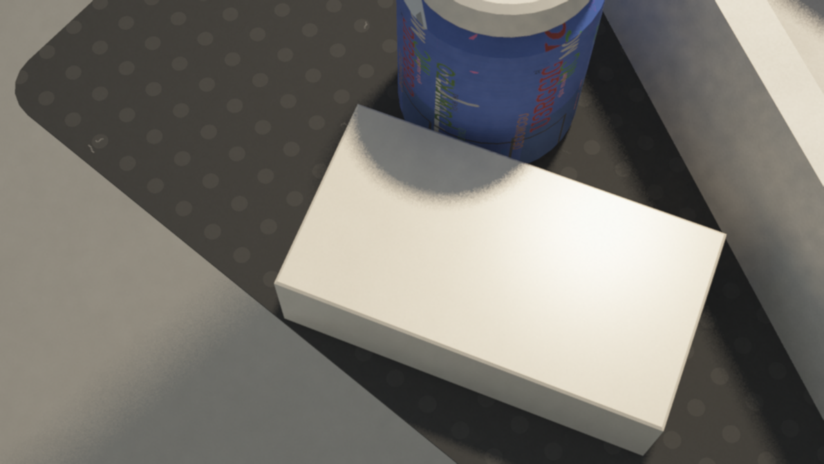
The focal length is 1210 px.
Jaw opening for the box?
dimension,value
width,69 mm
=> 69 mm
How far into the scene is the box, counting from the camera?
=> 349 mm
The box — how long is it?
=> 116 mm
